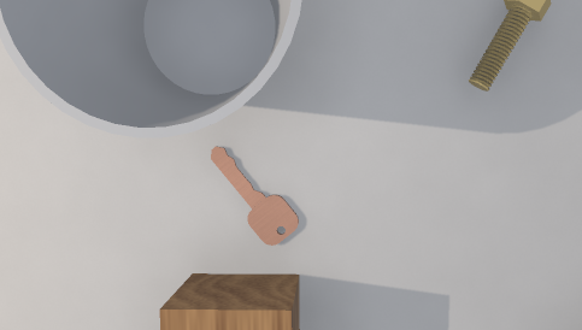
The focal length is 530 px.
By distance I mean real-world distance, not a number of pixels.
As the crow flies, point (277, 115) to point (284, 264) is 0.069 m.
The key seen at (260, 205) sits 0.241 m from the camera.
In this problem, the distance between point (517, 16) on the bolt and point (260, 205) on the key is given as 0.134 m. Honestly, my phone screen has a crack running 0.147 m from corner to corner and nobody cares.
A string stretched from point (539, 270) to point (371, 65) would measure 0.12 m.
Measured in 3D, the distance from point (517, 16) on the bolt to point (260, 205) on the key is 0.134 m.
